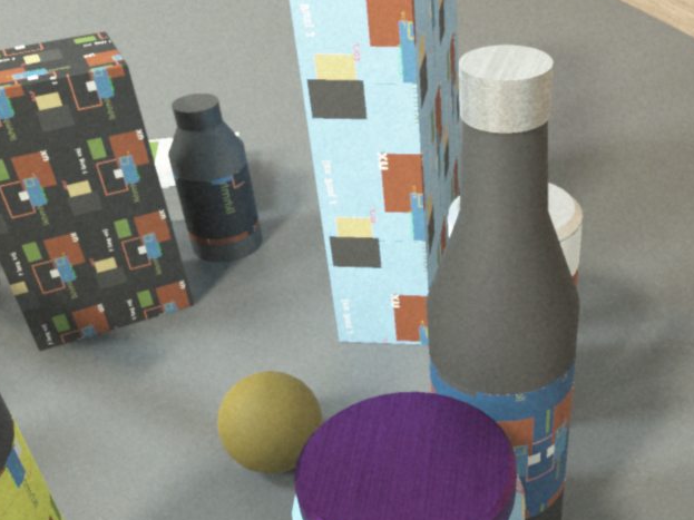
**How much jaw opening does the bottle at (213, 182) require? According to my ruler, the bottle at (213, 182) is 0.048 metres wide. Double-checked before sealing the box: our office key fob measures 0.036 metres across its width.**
0.048 metres

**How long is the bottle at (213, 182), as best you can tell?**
around 0.112 metres

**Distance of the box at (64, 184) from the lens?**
around 0.481 metres

